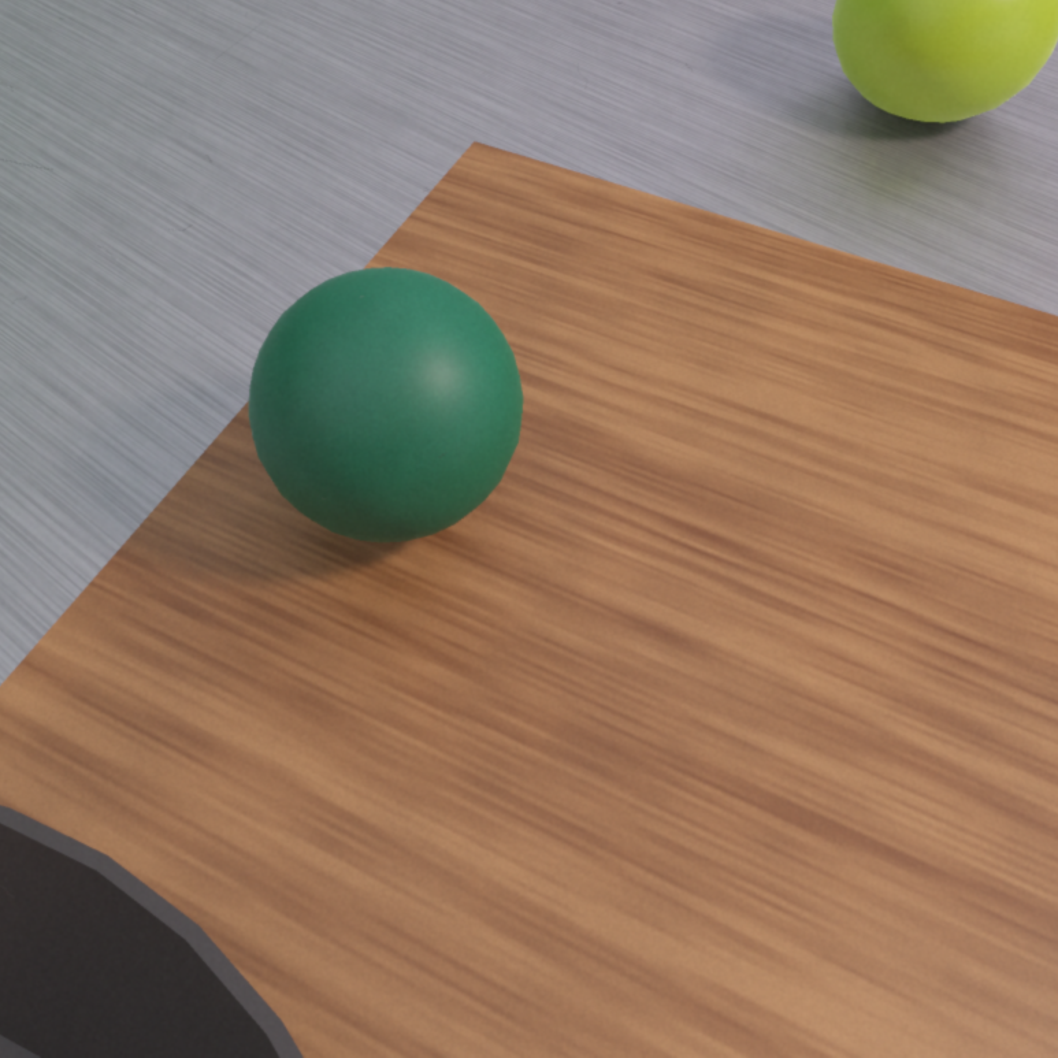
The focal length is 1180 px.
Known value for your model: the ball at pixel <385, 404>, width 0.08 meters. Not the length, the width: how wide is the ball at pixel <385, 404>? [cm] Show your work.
Actual size = 8.0 cm (from the question)
There's nothing to calculate: the width is 8.0 cm.
